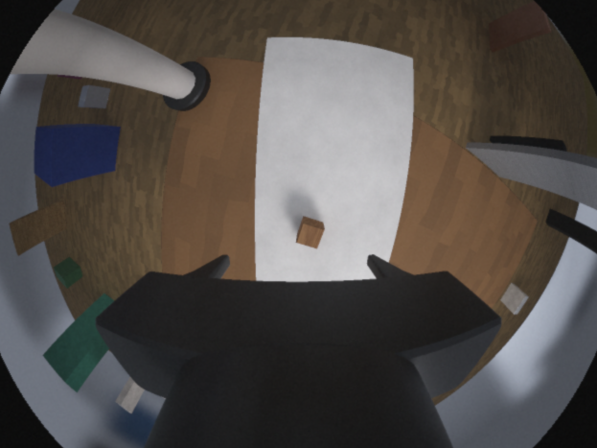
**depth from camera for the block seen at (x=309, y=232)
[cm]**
29.6 cm

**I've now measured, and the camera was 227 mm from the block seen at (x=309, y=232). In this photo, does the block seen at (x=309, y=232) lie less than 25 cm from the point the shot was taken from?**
yes

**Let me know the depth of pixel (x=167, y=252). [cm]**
27.9 cm

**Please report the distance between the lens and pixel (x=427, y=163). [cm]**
21.7 cm

